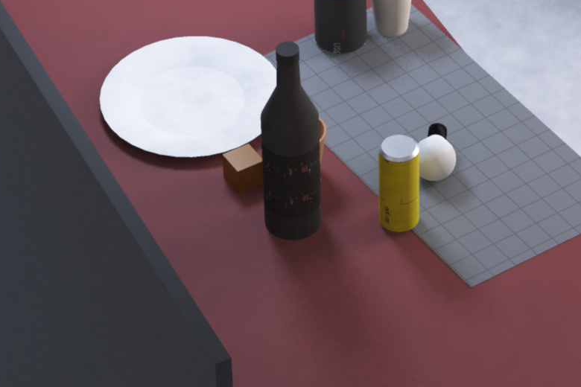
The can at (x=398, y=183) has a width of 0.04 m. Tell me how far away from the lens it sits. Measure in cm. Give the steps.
Physical size ≈ 4.0 cm (given)
Edge pixels: (378, 183), (418, 183)
Apparent size = 418 - 378 = 40 px
Focal length ≈ 3180 px
Depth = focal length * physical size / apparent size = 3180 * 4.0 / 40 = 318.0 cm
